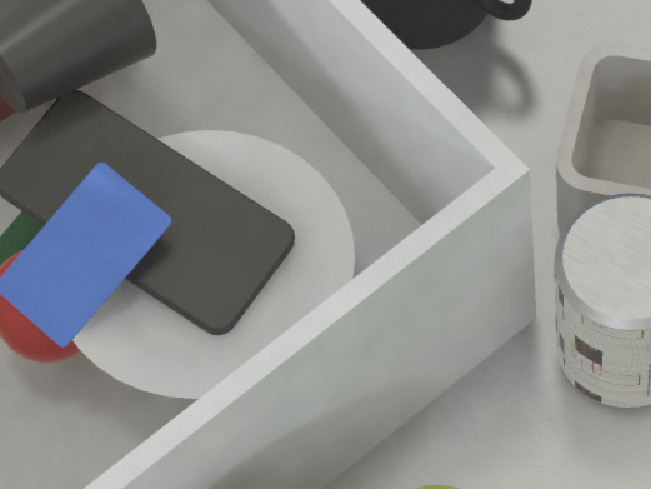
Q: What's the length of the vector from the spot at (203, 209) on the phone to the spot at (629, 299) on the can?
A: 9 in.
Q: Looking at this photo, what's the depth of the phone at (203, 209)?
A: 42 in.
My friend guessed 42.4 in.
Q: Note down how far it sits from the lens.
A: 42 in.
